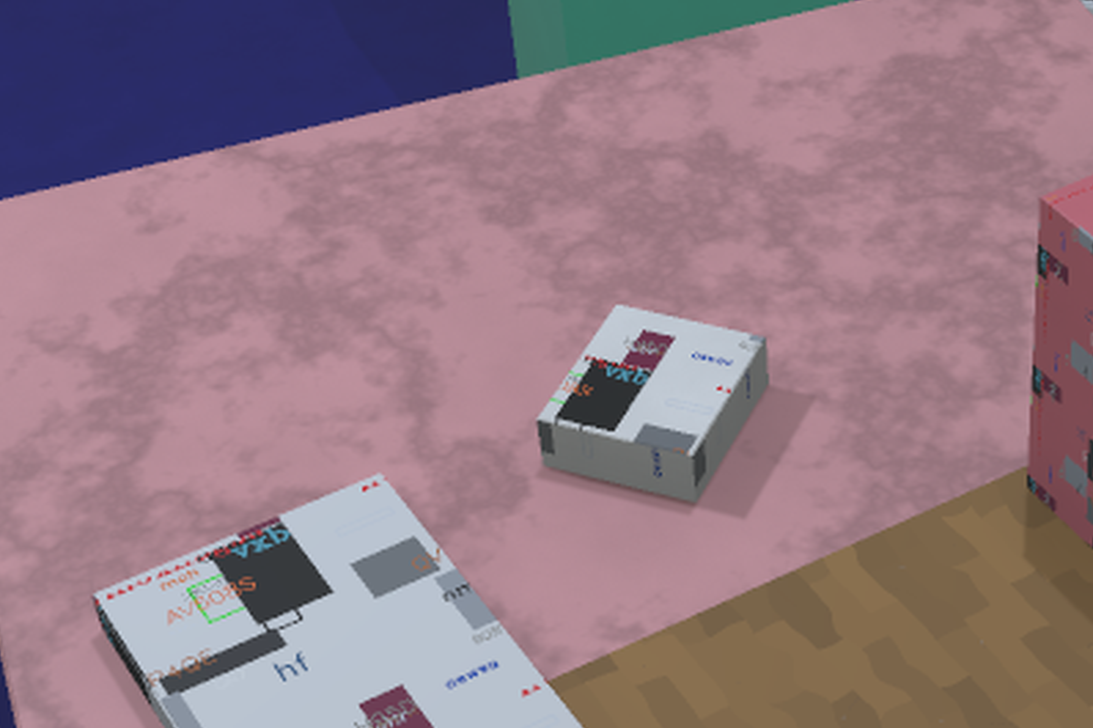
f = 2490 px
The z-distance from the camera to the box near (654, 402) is 104 cm.
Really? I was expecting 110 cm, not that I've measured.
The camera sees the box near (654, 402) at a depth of 104 cm.
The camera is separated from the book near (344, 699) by 93 cm.
